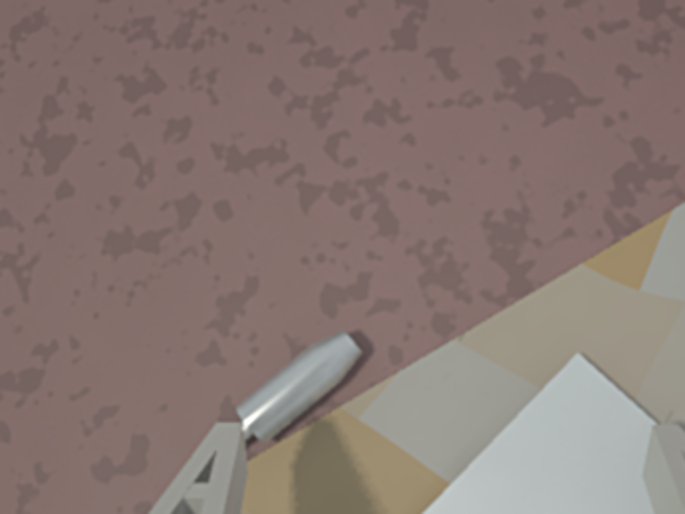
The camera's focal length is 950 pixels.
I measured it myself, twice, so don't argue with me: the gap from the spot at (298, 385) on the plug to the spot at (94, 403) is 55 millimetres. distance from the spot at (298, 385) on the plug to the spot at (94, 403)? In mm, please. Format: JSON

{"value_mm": 55}

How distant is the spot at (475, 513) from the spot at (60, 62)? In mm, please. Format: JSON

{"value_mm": 160}

